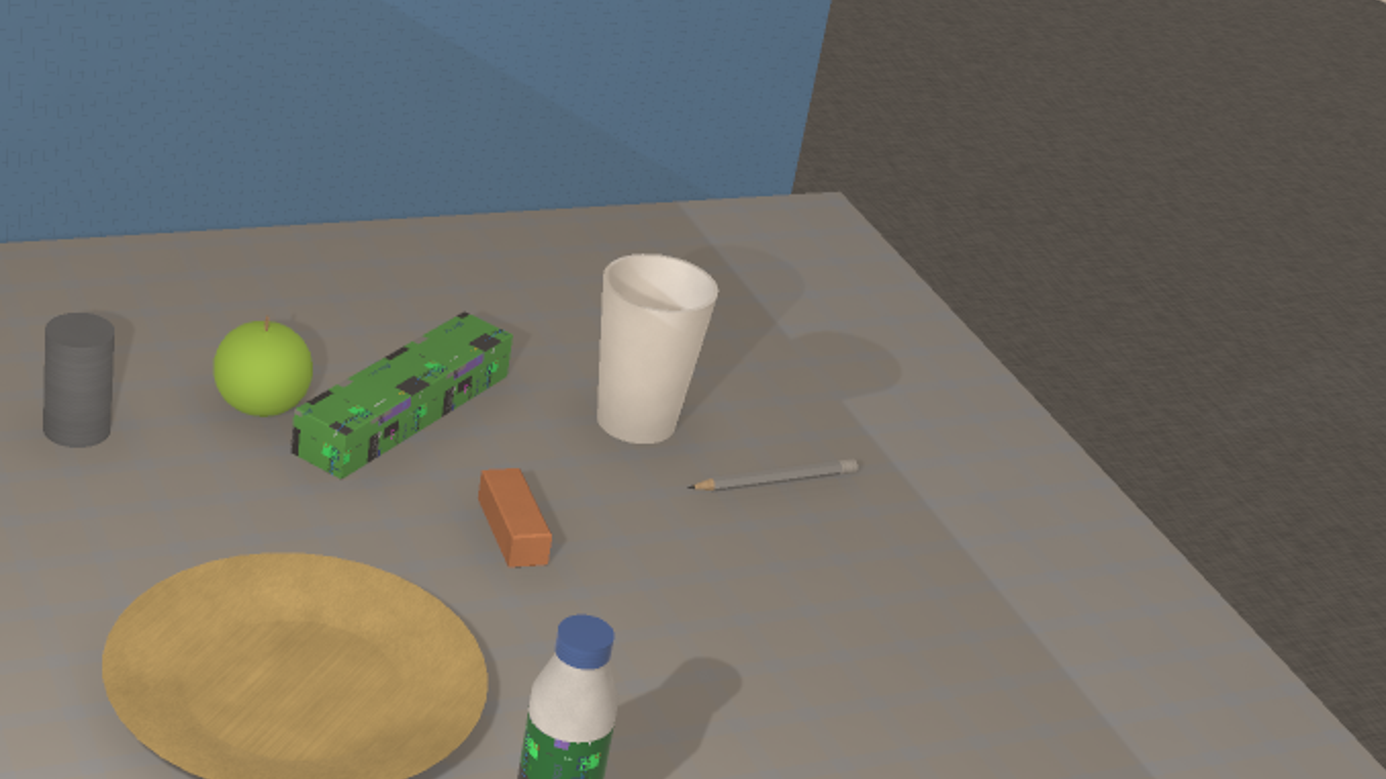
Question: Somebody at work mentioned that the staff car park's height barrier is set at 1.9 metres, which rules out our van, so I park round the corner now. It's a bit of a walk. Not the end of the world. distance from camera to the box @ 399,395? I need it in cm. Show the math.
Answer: Physical size ≈ 5.3 cm
Opposite edges: (381, 361), (421, 428)
Size in pixels = √((421 − 381)² + (428 − 361)²) = 78 px
Focal length ≈ 2410 px
Distance = focal length × physical size / size in pixels = 2410 × 5.3 / 78 = 163.8 cm
